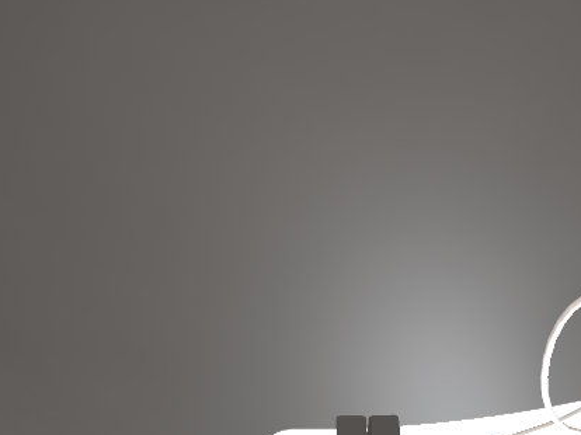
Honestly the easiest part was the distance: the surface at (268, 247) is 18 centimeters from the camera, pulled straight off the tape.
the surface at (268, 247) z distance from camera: 18 centimeters
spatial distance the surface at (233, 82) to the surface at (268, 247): 7.4 centimeters
